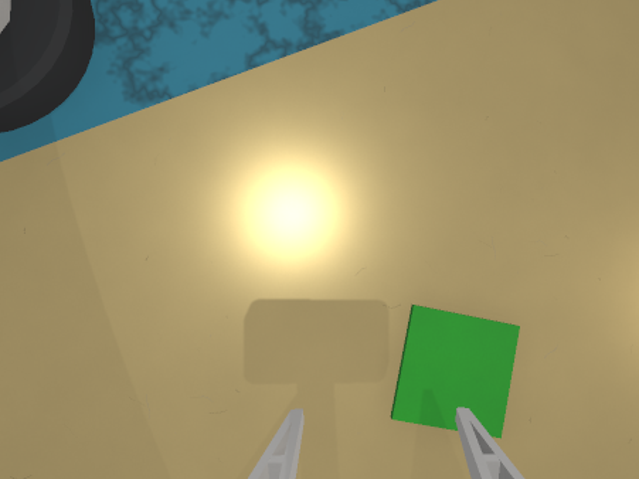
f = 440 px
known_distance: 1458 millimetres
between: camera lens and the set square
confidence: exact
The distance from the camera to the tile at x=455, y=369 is 185 millimetres.
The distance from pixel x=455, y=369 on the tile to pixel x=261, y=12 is 177 millimetres.
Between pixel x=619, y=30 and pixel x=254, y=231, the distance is 198 millimetres.
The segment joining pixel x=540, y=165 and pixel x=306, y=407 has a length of 150 millimetres.
